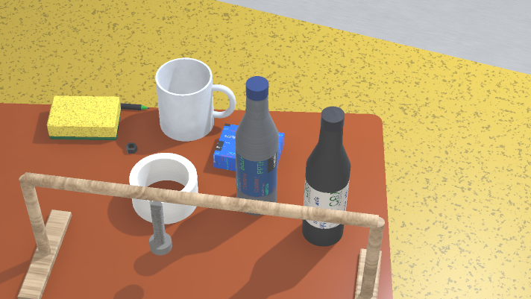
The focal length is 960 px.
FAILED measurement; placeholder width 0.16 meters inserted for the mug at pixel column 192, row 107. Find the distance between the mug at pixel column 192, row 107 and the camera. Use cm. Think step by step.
True size ≈ 12.4 cm
Endpoints: (158, 70), (212, 127)
Apparent size = √((212 − 158)² + (127 − 70)²) = 79 px
Distance from the camera = focal length × true size ÷ apparent size = 960 × 12.4 ÷ 79 = 150.7 cm
